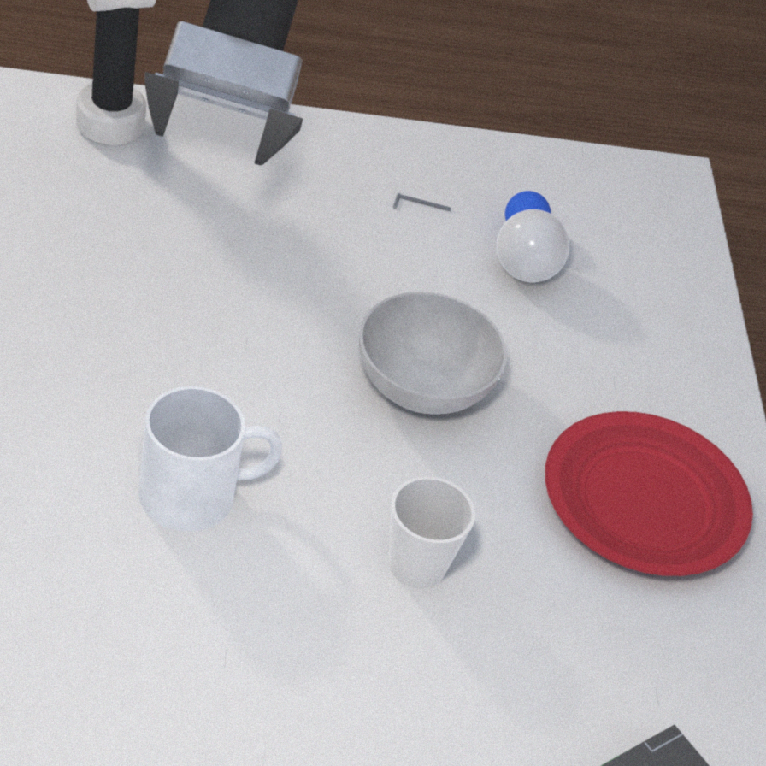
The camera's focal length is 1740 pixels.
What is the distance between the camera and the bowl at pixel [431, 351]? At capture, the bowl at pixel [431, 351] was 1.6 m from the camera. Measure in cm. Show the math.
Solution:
Depth = 160.0 cm (from the question)
There's nothing to calculate: the depth is 160.0 cm.
